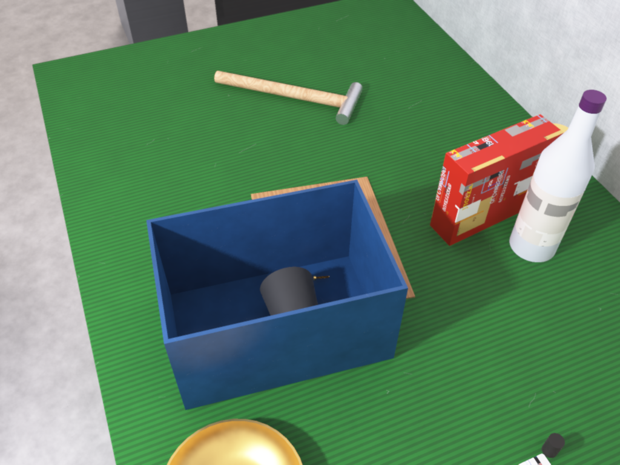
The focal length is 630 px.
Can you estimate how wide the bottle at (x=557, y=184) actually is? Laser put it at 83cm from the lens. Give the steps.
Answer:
Distance ≈ 83.0 cm, as given
Edges: (537, 164), (586, 186)
Apparent span = √((586 - 537)² + (186 - 164)²) = 54 px
Actual span = distance · apparent span / focal length = 83.0 · 54 / 630 = 7.1 cm
